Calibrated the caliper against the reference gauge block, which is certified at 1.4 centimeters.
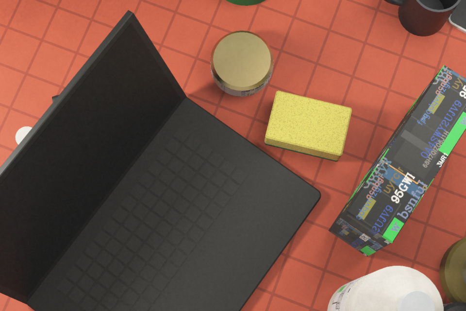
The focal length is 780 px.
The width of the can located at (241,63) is 8.3 centimeters.
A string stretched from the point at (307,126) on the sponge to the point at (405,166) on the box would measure 17.9 centimeters.
